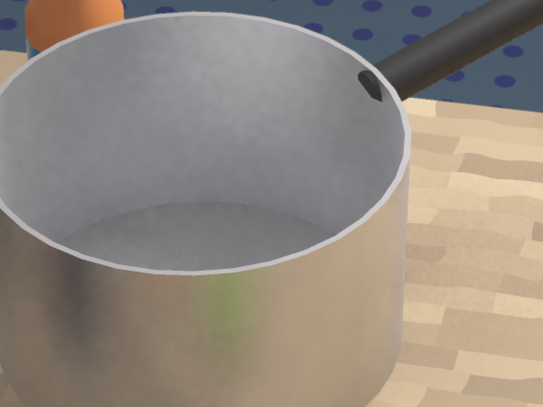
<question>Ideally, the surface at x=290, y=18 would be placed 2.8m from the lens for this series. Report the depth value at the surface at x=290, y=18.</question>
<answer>Approximately 3.13m.</answer>
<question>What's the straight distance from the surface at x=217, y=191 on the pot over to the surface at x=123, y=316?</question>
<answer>Approximately 0.21m.</answer>
